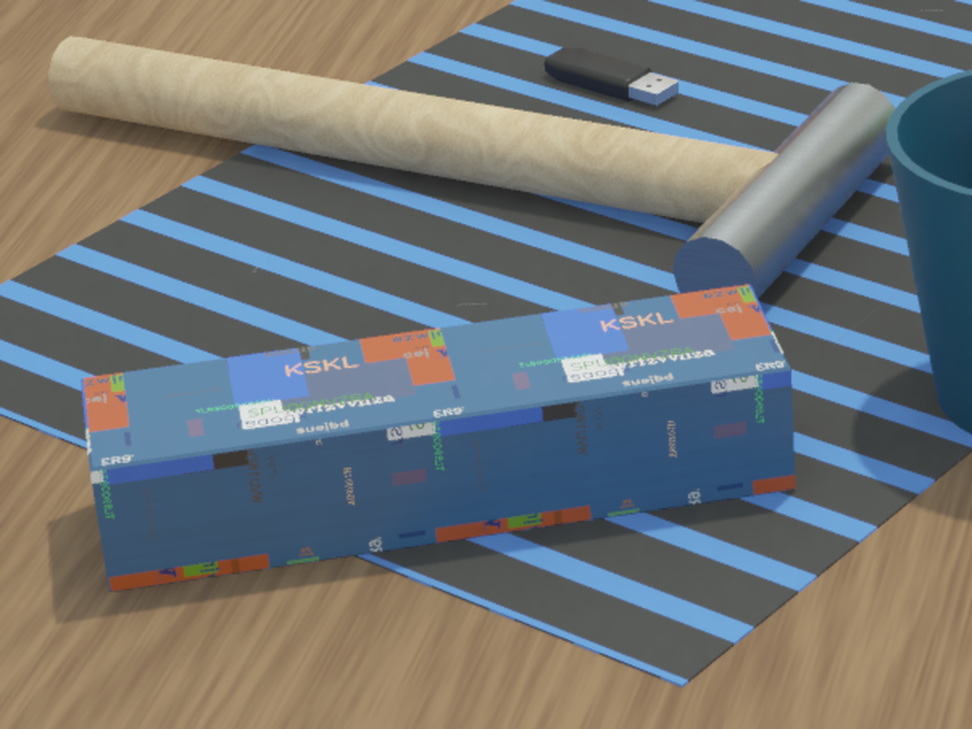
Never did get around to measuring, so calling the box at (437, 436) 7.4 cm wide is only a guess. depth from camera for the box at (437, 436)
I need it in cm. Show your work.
Real size ≈ 5.9 cm
Endpoints: (427, 330), (457, 539)
Apparent size = √((457 − 427)² + (539 − 330)²) = 211 px
Focal length ≈ 3350 px
Distance from the camera = focal length × real size / apparent size = 3350 × 5.9 / 211 = 93.7 cm
